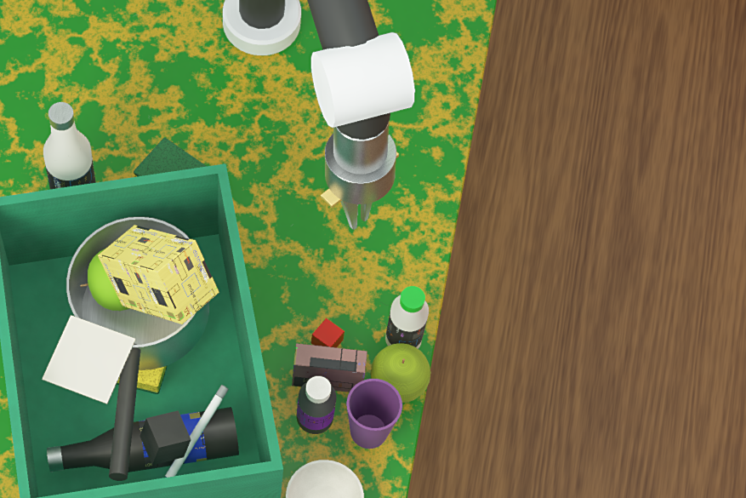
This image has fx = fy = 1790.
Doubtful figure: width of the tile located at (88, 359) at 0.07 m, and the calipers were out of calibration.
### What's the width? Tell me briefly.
I'd put it at 0.08 m.

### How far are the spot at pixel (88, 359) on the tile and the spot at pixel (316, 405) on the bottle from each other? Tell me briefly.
I'd say 0.28 m.

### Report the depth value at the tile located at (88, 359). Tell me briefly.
Somewhere near 2.14 m.

